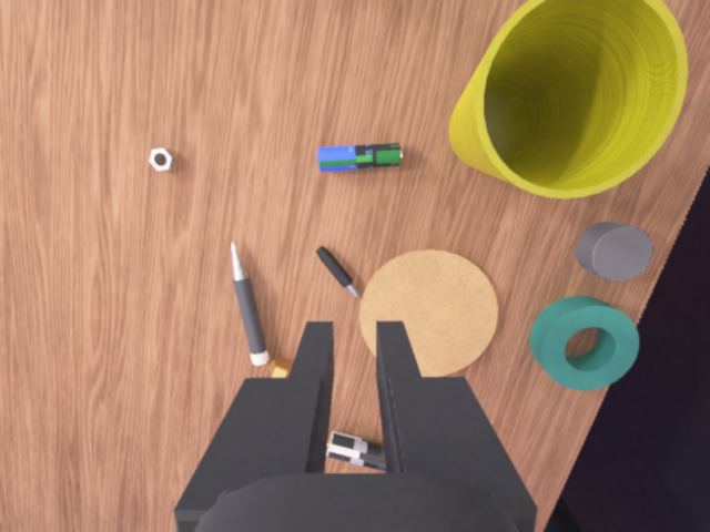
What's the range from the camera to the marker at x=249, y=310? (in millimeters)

The depth of the marker at x=249, y=310 is 250 mm.

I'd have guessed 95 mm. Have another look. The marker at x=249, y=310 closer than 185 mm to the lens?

No

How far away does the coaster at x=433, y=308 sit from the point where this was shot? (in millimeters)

The range from the camera to the coaster at x=433, y=308 is 251 mm.

